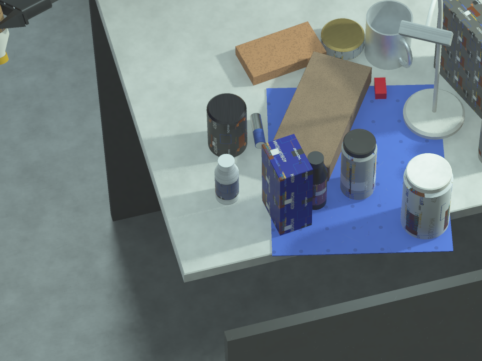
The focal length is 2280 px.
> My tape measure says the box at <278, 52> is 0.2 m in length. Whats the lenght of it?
0.2 m
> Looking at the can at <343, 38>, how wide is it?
0.1 m
